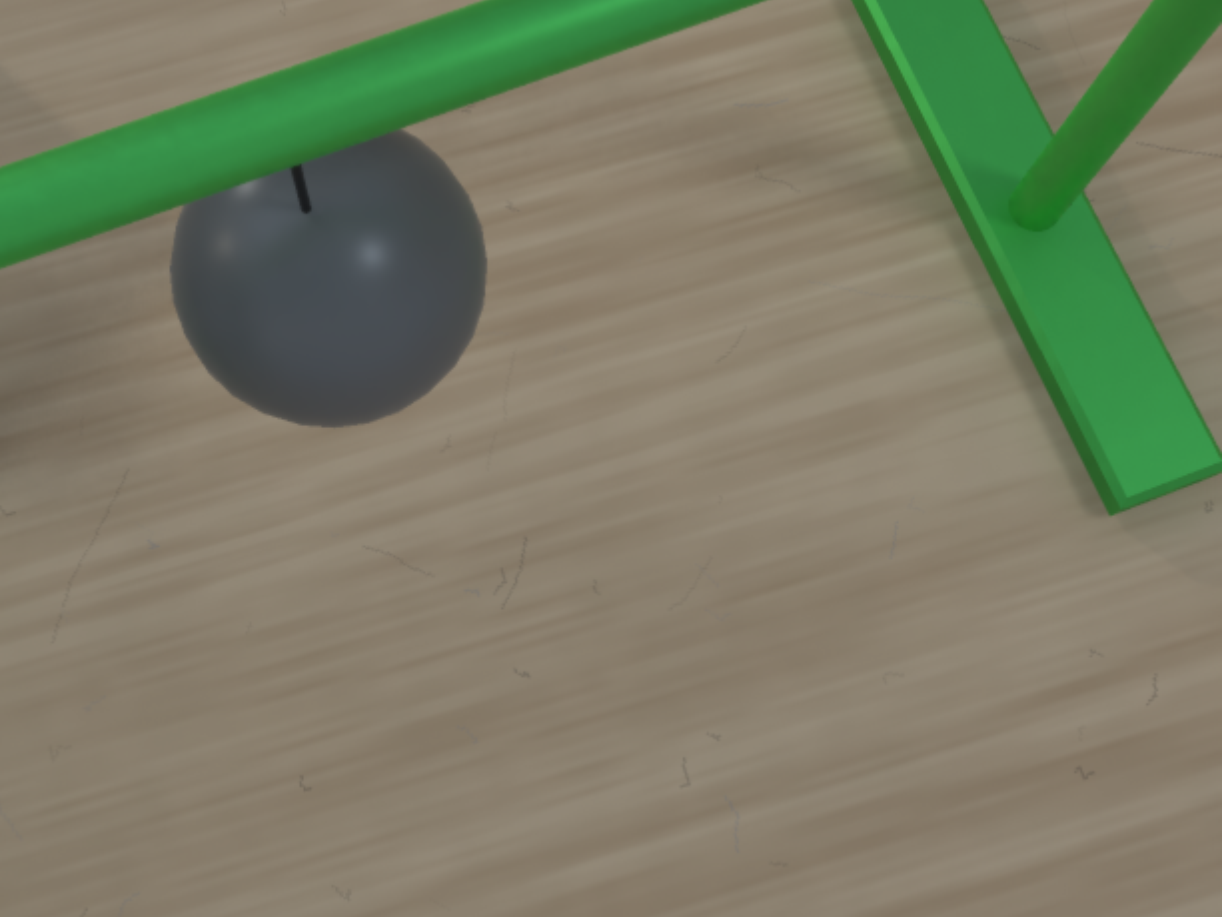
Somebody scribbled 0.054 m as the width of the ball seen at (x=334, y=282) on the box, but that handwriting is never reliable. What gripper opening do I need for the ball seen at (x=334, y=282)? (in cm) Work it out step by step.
Distance: about 29.9 cm
Endpoints: (190, 344), (482, 241)
Span in pixels = sqrt((482 - 190)^2 + (344 - 241)^2) = 310 px
Focal length: about 1730 px
Physical span = distance * span in pixels / focal length = 29.9 * 310 / 1730 = 5.4 cm
